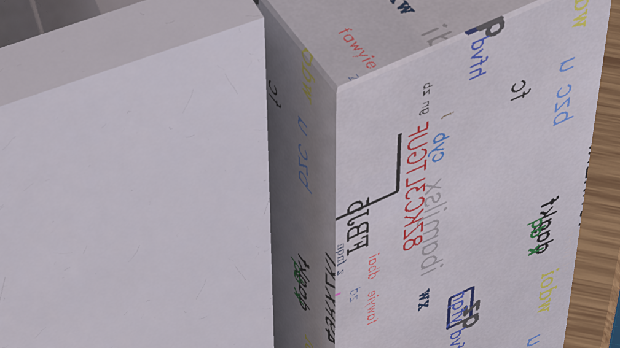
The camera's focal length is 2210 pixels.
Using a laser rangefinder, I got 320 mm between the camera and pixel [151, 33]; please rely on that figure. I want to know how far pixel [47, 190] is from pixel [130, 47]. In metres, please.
Straight line: 0.026 m.
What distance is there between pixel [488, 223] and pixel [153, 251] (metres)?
It comes to 0.063 m.
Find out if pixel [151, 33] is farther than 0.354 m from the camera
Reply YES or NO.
NO
